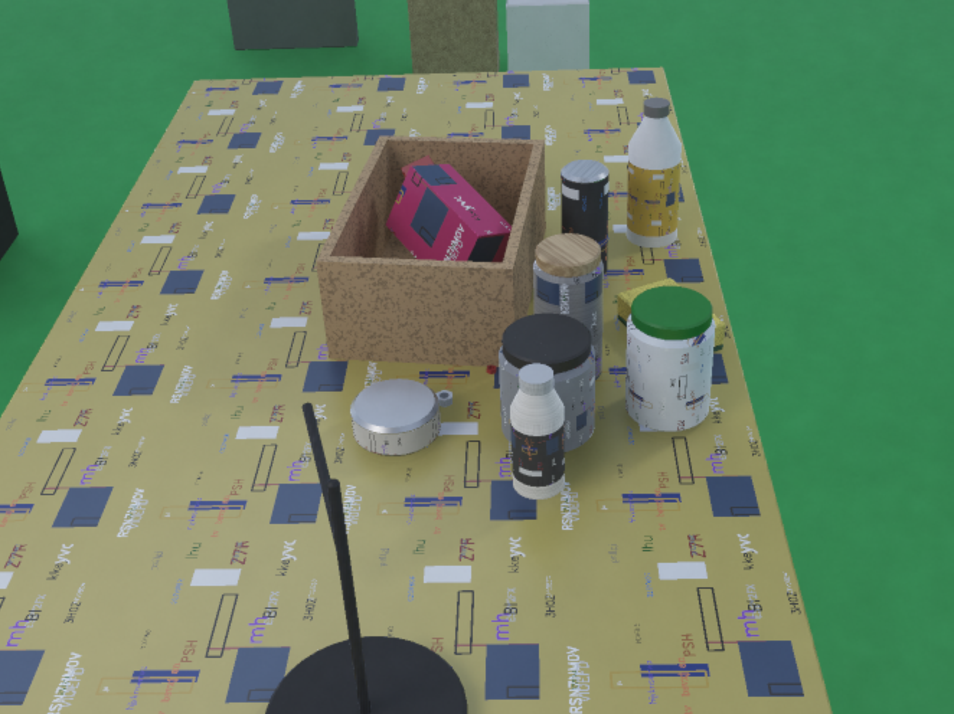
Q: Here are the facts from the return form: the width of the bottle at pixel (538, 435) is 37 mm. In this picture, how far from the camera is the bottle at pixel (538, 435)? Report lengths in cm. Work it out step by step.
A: Physical size ≈ 3.7 cm (your figure)
Endpoints: (510, 431), (564, 431)
Apparent size = 564 − 510 = 54 px
Focal length ≈ 1230 px
Distance from the camera = focal length × physical size / apparent size = 1230 × 3.7 / 54 = 84.3 cm
